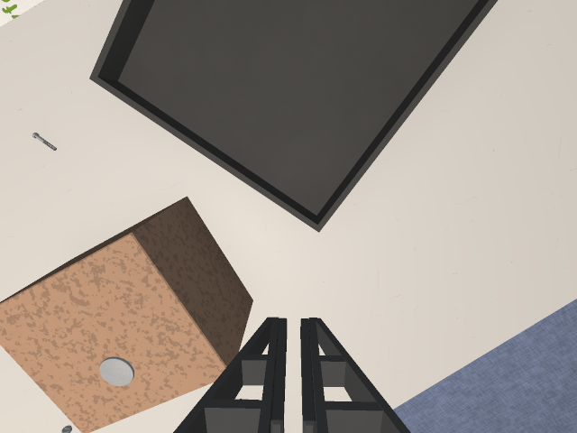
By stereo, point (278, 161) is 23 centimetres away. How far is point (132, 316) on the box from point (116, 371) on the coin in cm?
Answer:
~4.1 centimetres
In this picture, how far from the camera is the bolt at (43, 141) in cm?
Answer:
~23.4 centimetres
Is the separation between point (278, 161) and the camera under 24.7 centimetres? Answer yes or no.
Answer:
yes
